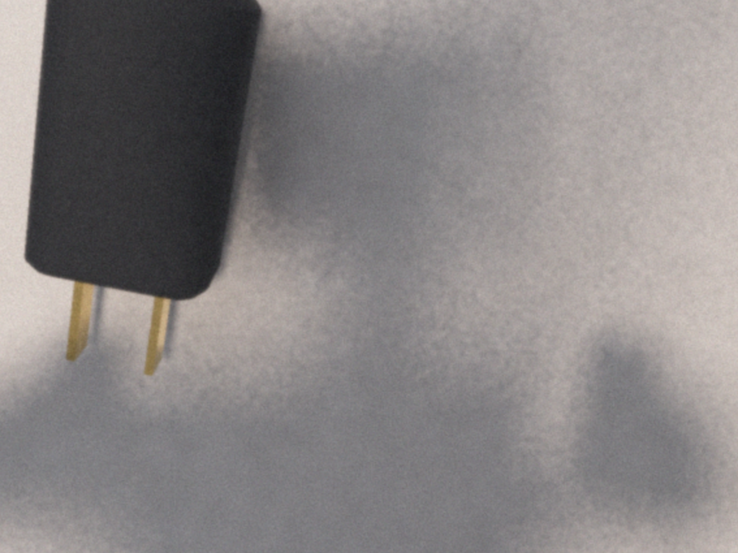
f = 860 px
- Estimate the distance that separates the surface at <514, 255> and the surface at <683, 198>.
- 1.2in.
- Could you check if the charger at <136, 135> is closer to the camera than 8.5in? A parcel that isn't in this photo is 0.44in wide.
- Yes.
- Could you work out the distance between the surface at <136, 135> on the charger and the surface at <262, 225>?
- 1.3in.
